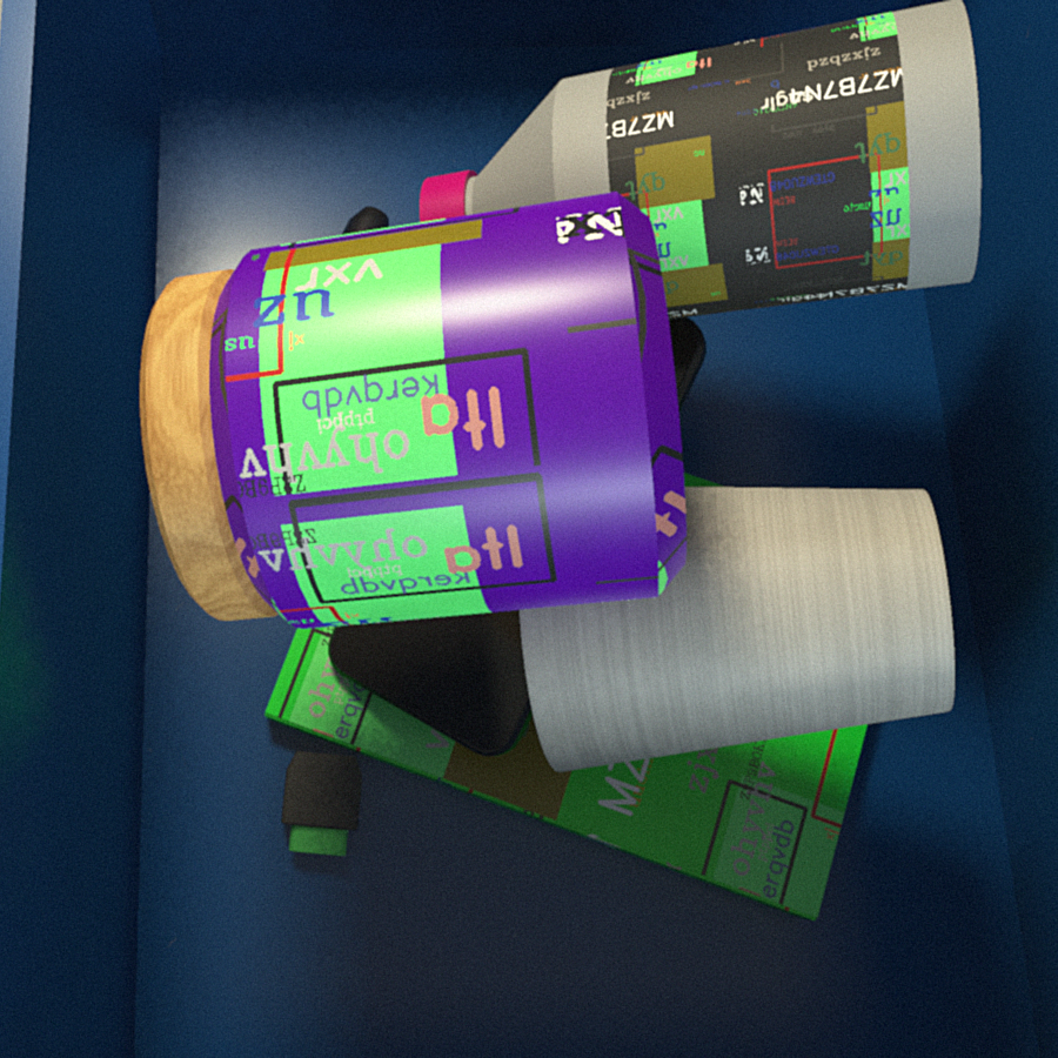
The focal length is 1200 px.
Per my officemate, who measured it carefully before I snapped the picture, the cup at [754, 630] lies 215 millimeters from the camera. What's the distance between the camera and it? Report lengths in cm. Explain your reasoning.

Depth = 21.5 cm (as stated)
There's nothing to calculate: the depth is 21.5 cm.
